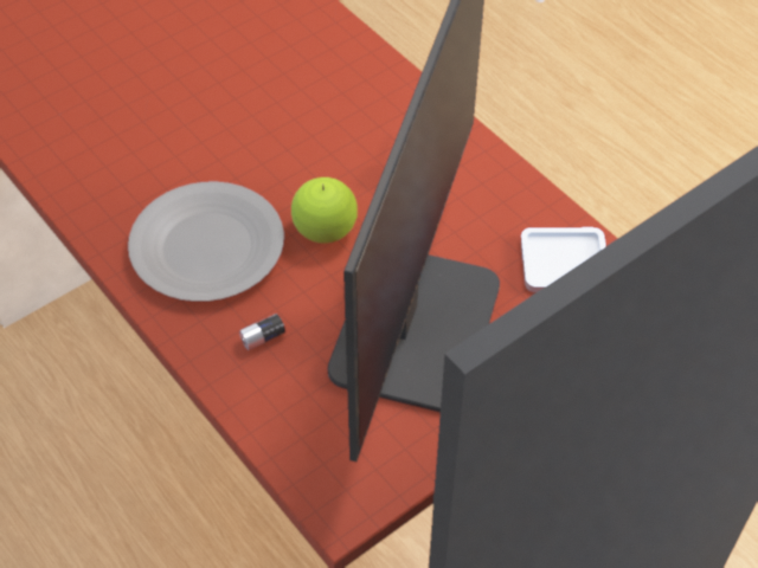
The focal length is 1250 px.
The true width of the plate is 19 cm.
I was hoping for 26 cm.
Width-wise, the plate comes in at 19 cm.
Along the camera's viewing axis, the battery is 150 cm out.
